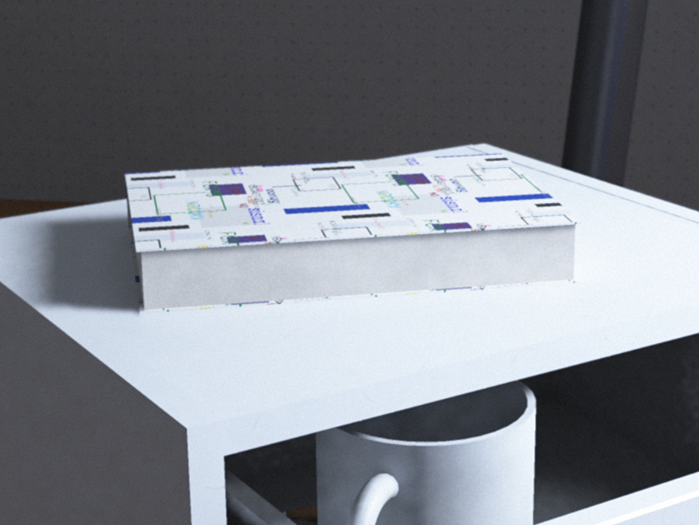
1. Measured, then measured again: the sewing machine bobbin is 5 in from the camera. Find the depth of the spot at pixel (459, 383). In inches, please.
Approx. 21.8 in.
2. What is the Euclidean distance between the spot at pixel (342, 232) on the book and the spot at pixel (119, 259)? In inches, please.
Approx. 4.6 in.
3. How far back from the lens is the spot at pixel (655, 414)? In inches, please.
Approx. 29.3 in.
